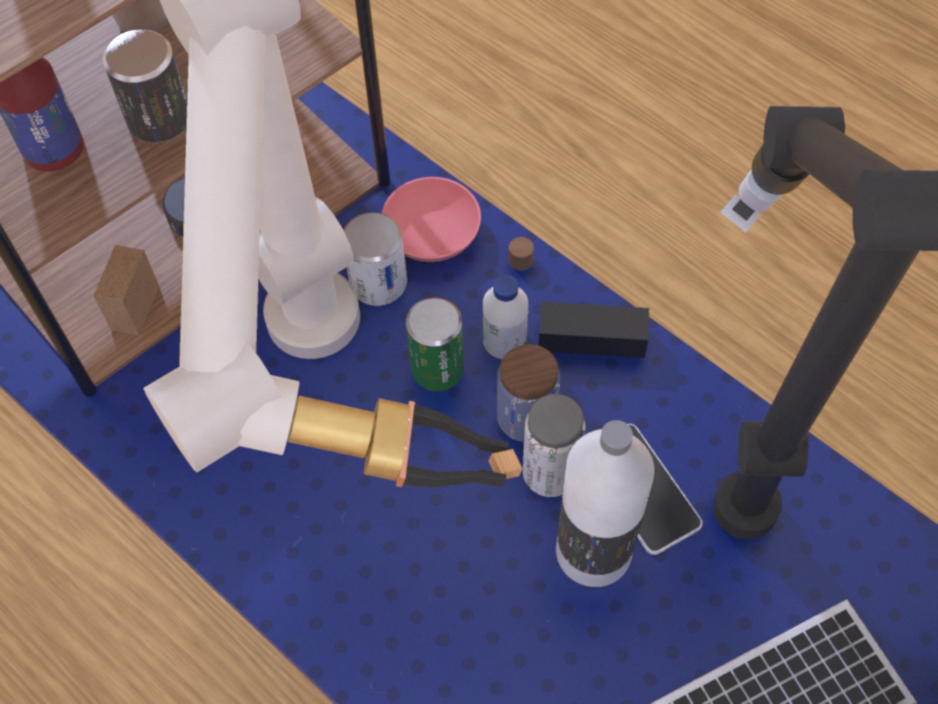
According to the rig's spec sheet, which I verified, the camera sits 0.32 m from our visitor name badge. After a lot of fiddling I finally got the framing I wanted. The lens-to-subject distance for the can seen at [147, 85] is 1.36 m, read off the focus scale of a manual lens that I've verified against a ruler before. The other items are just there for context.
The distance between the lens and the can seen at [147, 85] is 1.36 m.
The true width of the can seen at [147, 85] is 0.07 m.
